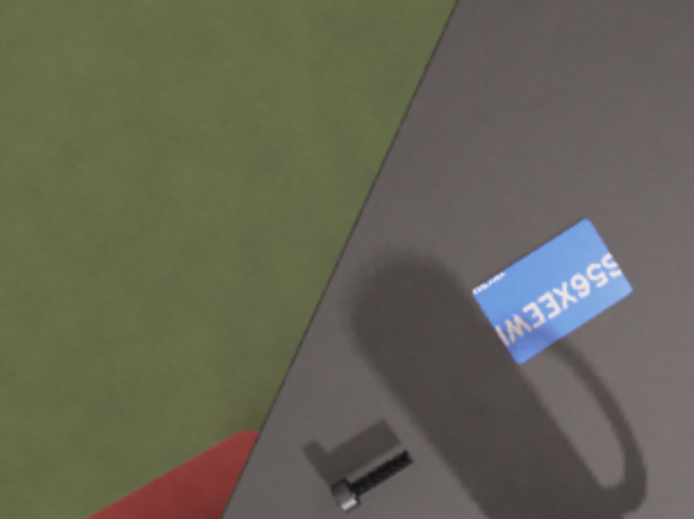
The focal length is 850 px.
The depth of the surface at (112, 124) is 132.1 centimeters.
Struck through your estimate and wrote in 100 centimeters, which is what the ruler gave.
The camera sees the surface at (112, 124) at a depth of 100 centimeters.
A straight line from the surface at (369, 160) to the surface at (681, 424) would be 63.1 centimeters long.
